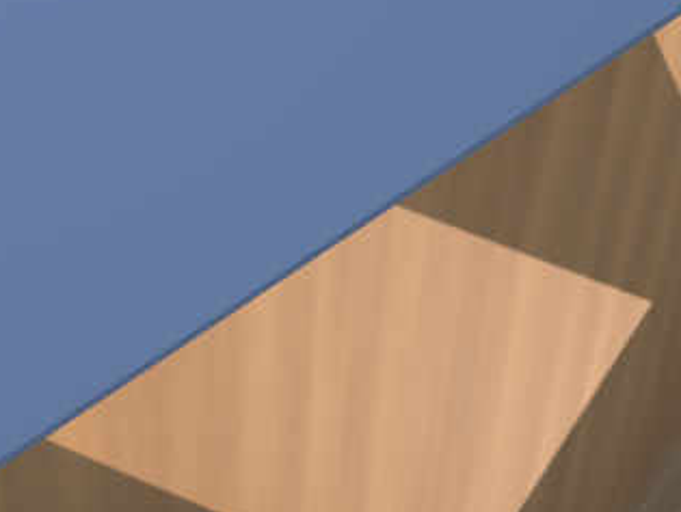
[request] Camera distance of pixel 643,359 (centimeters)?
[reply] 13.2
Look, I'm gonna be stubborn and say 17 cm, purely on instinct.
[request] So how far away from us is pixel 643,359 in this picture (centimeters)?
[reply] 13.2
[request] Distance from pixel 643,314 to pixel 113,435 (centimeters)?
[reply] 6
